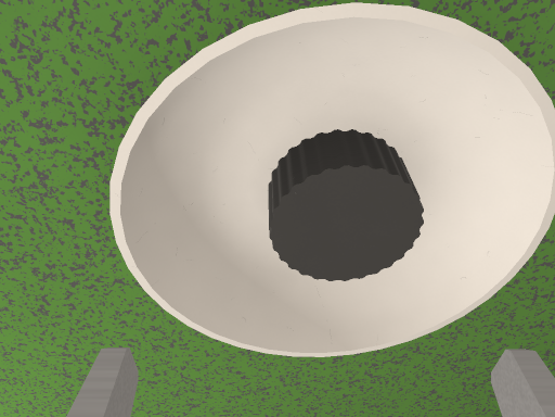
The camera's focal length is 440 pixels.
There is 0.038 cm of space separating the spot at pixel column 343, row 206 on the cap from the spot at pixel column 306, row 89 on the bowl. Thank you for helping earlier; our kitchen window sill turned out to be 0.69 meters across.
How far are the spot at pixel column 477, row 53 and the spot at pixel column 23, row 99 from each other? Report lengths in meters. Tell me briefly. 0.132 meters
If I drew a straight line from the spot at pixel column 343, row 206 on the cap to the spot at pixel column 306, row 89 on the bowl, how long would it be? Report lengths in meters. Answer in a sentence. That 0.038 cm doesn't fit this picture. I'd estimate 0.038 meters.
